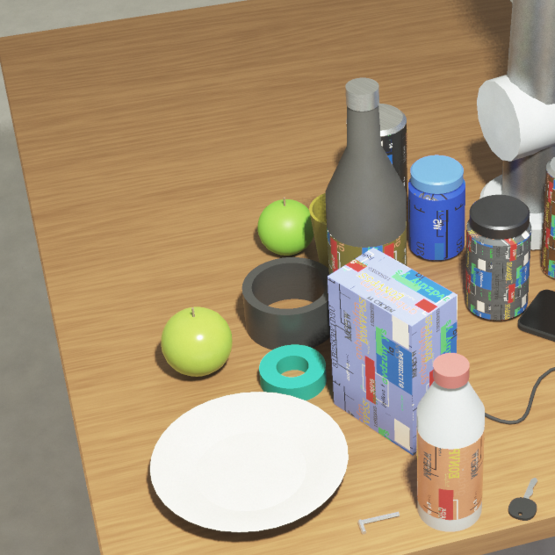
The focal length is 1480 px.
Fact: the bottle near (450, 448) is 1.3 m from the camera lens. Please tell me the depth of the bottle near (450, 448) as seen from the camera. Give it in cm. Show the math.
Distance ≈ 130.0 cm (as stated)
No estimate is needed, so the answer is 130.0 cm.
